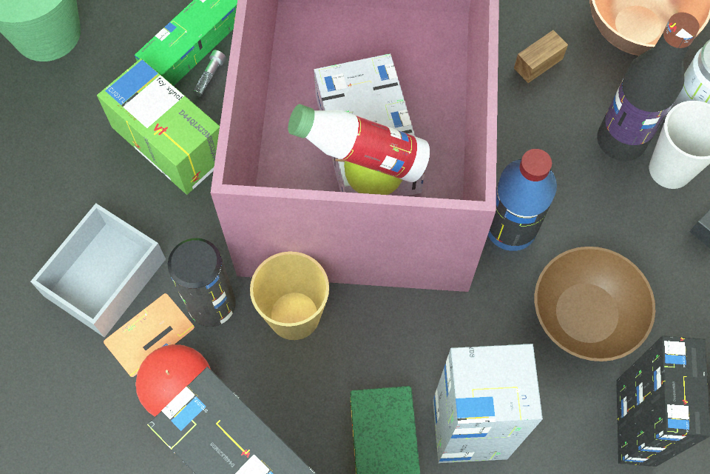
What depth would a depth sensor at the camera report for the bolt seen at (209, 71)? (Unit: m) around 1.167 m
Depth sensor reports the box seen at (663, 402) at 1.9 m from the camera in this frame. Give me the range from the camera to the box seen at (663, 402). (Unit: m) 1.9 m
